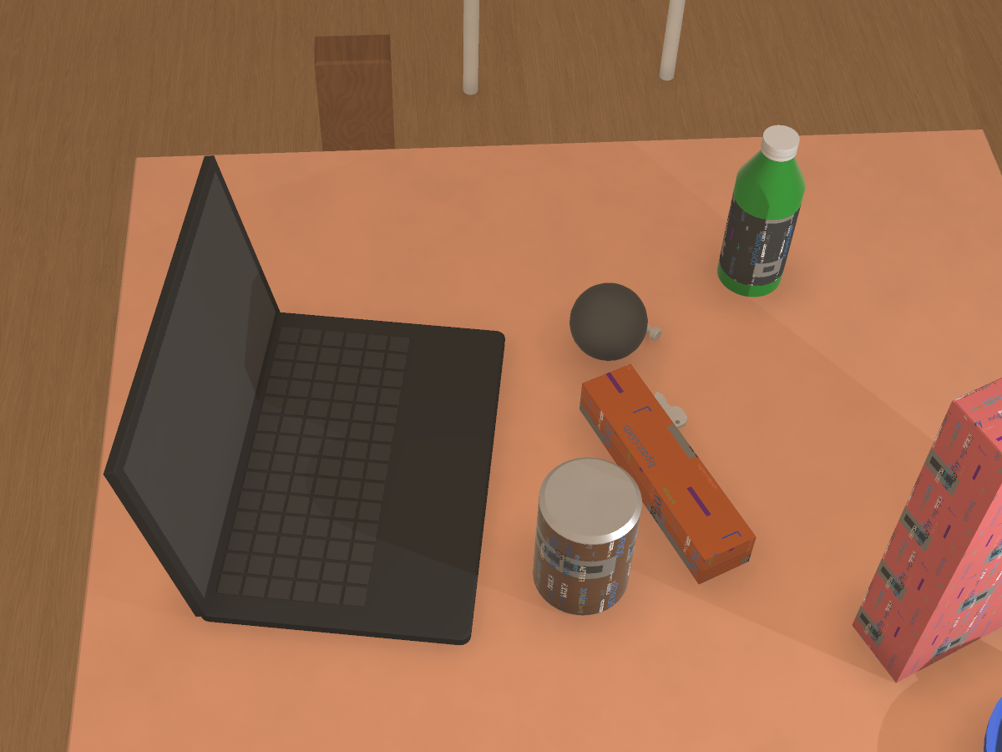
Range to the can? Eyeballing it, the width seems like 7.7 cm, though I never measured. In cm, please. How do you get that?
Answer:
Actual size ≈ 7.0 cm
Endpoints: (536, 532), (634, 540)
Size in the image = √((634 - 536)² + (540 - 532)²) = 98 px
Focal length ≈ 1440 px
Distance = focal length × actual size / size in the image = 1440 × 7.0 / 98 = 102.9 cm
